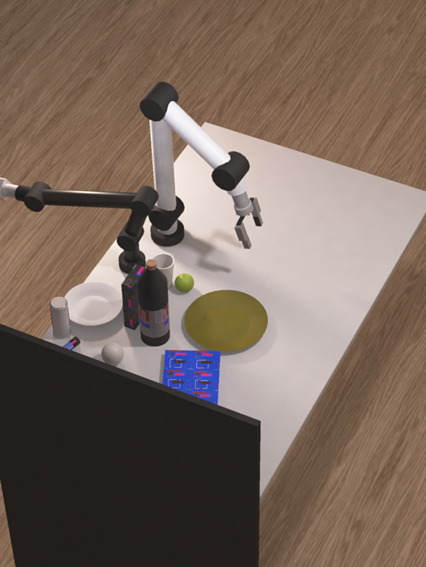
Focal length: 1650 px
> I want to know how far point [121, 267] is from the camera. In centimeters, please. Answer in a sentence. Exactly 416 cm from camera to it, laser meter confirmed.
The camera is 416 cm from point [121, 267].
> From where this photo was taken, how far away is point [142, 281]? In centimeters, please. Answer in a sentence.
The depth is 386 cm.
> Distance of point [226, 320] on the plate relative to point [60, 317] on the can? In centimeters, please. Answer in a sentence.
I get 41 cm.
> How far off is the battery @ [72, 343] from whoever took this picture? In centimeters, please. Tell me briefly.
Depth: 398 cm.
